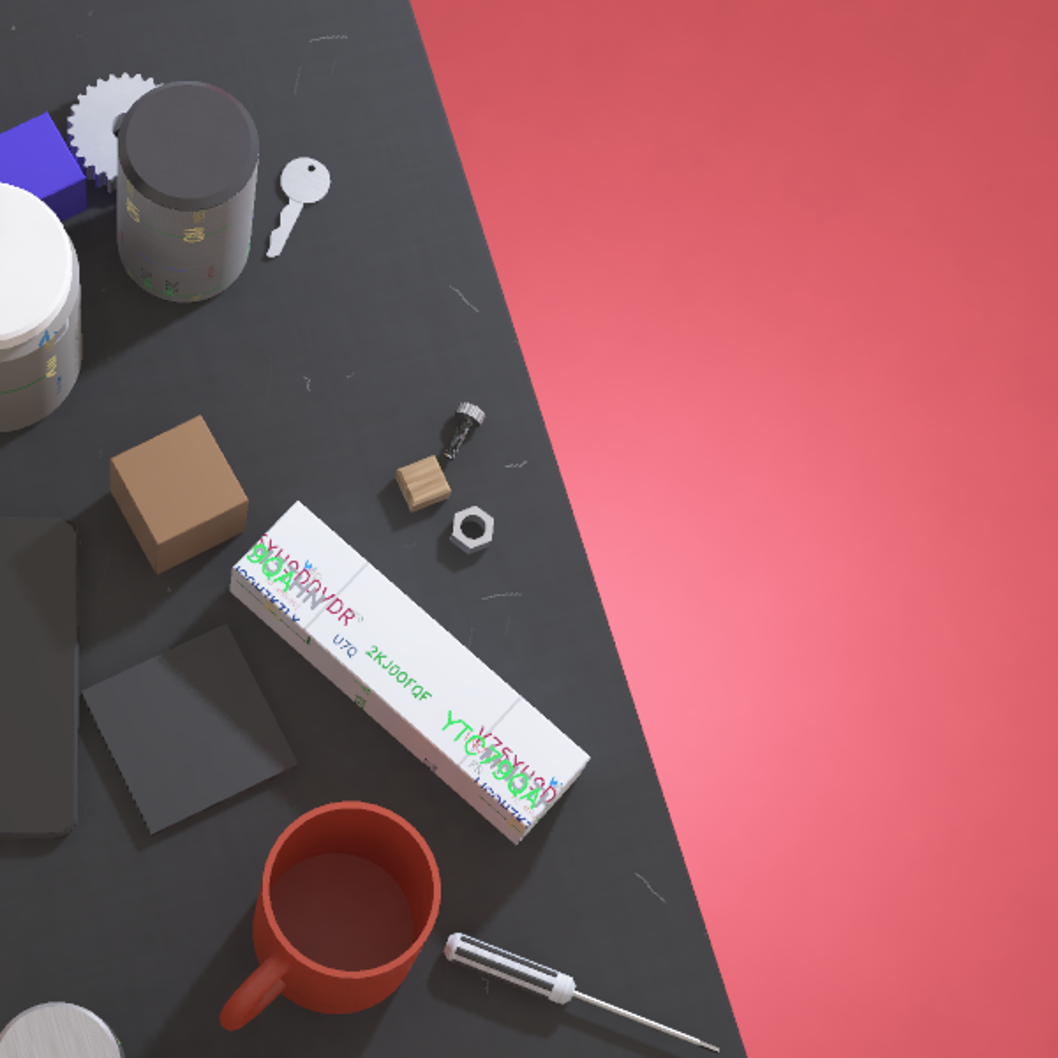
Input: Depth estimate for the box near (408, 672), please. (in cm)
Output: 141
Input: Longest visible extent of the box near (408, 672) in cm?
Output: 19
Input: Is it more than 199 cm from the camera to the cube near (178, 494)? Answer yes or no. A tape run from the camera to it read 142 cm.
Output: no
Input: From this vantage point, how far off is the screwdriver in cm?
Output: 140
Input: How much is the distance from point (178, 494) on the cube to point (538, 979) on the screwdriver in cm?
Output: 28
